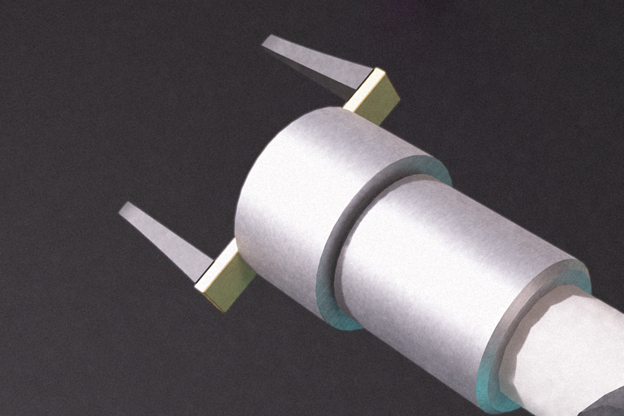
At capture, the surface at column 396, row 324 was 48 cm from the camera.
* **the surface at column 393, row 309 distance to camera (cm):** 47.9
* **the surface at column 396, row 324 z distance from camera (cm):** 48
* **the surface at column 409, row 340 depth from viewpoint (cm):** 47.8
